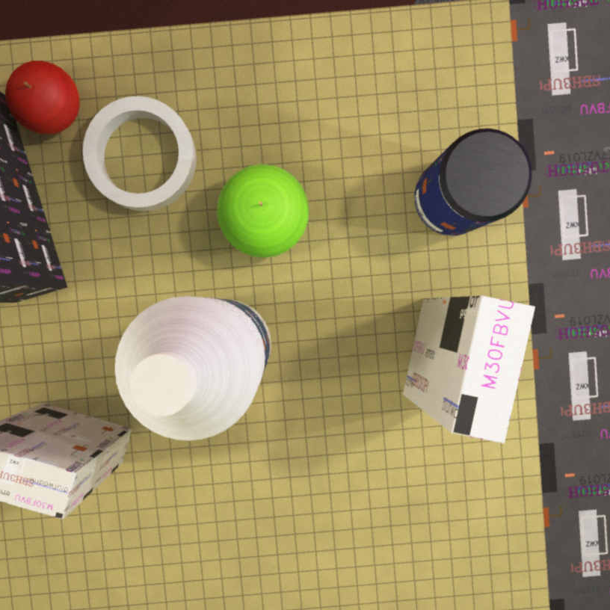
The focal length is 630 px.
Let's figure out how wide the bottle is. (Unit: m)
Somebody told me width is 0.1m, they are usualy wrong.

0.087m.

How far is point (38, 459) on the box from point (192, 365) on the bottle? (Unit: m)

0.209m.

